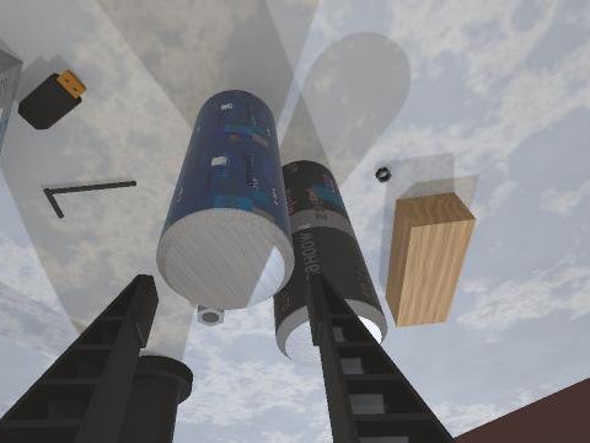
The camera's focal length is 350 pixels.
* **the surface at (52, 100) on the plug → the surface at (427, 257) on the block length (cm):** 28
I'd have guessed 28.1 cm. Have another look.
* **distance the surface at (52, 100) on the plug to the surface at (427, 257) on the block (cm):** 28
